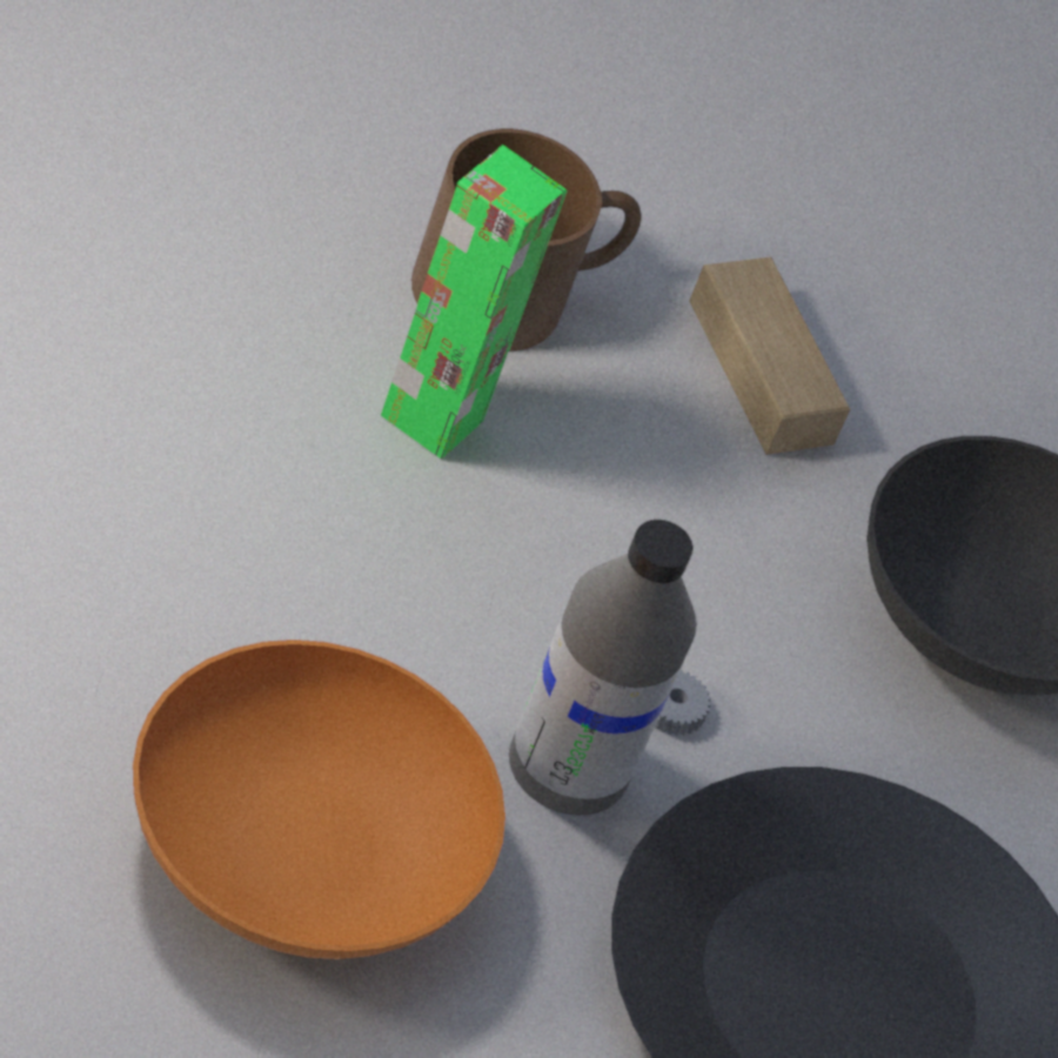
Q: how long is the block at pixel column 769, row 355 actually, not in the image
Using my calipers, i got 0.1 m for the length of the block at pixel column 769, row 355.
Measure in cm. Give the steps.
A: Real size = 10.0 cm, as given
Answer: 10.0 cm
